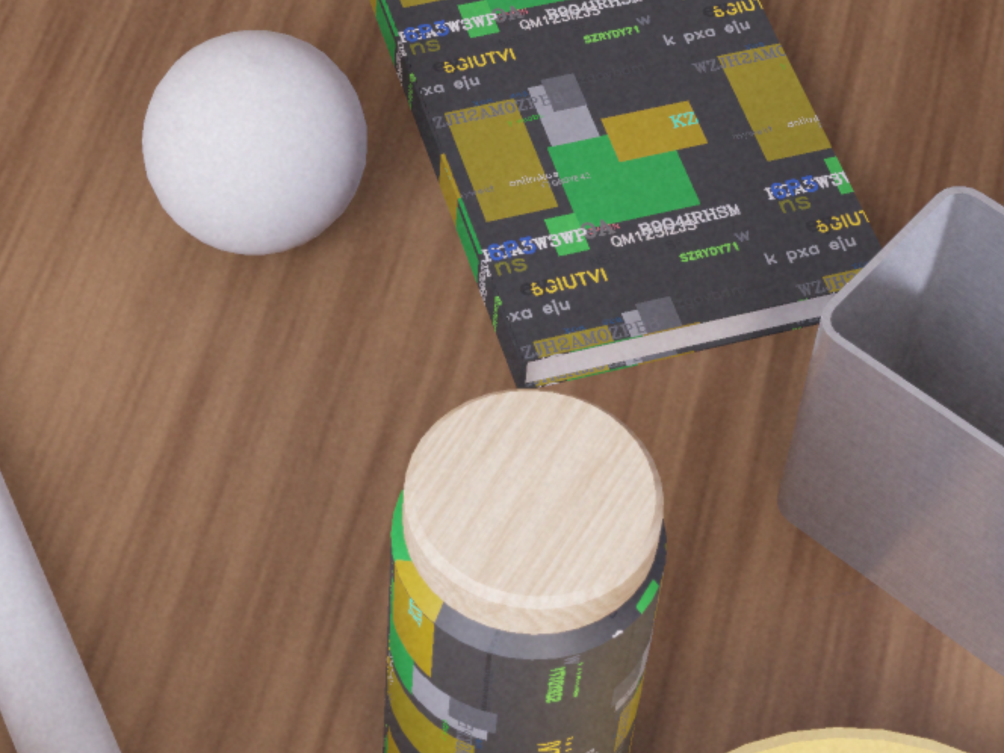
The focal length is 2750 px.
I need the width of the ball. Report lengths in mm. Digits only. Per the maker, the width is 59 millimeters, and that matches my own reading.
59
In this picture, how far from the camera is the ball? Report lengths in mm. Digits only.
708
